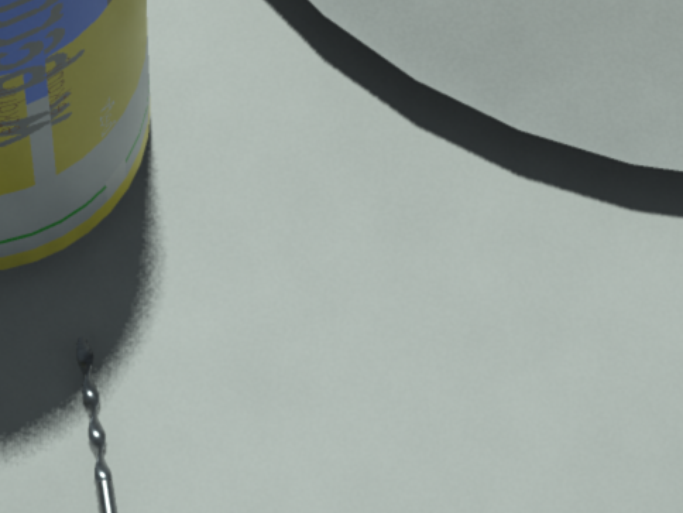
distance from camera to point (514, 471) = 631 millimeters
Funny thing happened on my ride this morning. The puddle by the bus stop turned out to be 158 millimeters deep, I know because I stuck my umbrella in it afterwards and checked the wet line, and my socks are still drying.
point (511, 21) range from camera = 656 millimeters
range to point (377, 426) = 633 millimeters
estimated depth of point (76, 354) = 635 millimeters
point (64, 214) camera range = 626 millimeters
